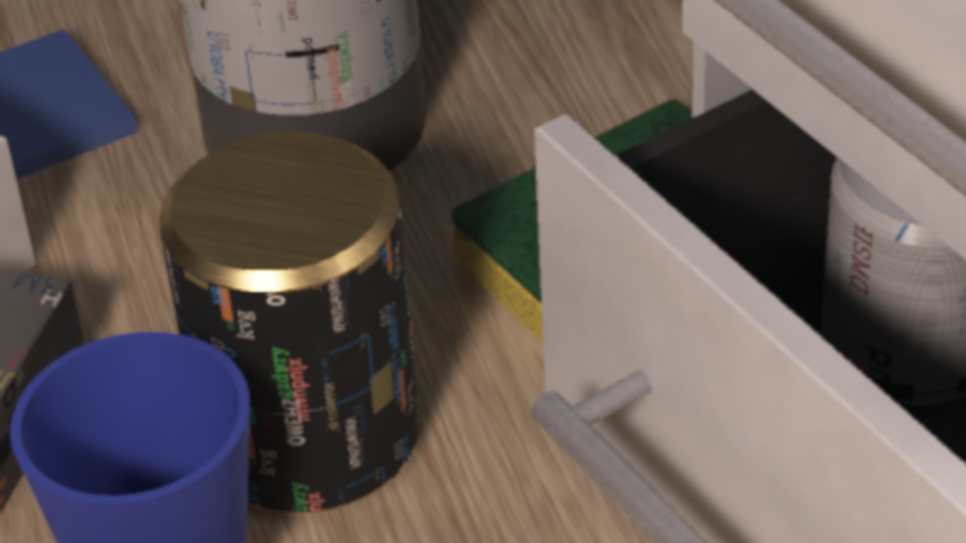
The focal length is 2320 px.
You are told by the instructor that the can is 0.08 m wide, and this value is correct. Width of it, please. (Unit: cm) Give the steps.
True size = 8.0 cm (given)
No estimate is needed, so the answer is 8.0 cm.
